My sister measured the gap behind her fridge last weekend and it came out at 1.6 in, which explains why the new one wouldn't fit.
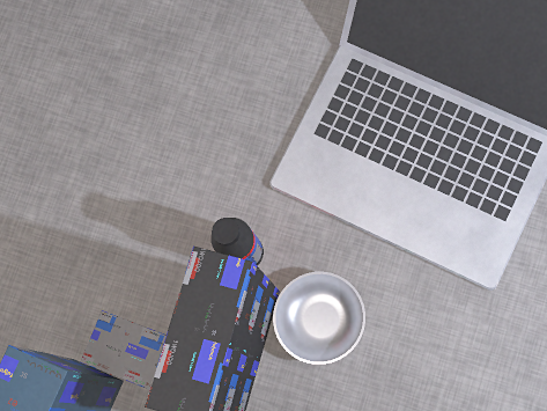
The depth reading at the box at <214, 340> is 40.7 in.
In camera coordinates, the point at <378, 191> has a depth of 49.8 in.
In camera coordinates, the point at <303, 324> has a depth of 49.2 in.
